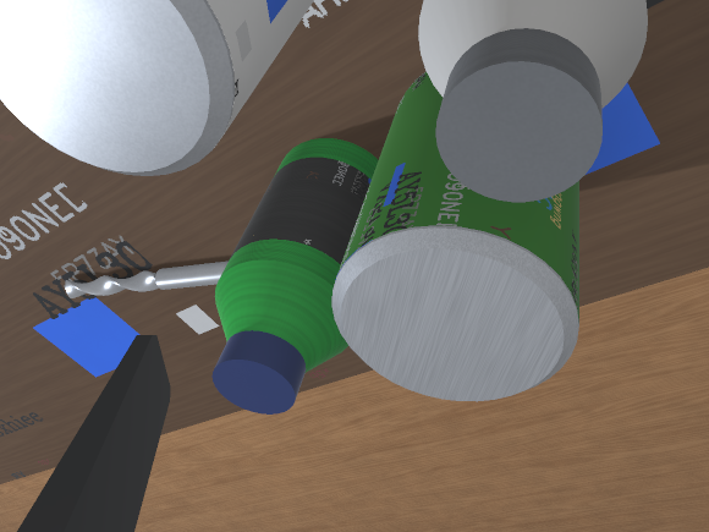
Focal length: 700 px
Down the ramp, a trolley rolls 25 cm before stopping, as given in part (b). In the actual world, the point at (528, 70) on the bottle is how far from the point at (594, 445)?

153.4 cm

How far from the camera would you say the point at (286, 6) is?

18.3 cm

